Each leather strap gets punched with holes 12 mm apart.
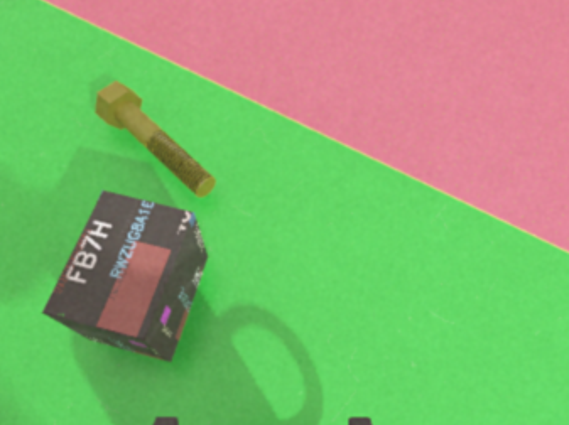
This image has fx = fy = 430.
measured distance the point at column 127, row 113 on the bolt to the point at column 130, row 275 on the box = 161 mm
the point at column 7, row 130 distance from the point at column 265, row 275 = 248 mm
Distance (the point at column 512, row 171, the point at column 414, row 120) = 369 mm
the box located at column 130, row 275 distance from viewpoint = 233 mm
